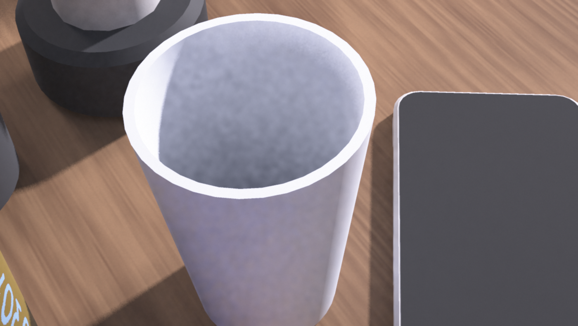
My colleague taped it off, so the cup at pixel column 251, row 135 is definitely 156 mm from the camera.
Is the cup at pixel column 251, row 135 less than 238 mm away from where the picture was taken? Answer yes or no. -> yes
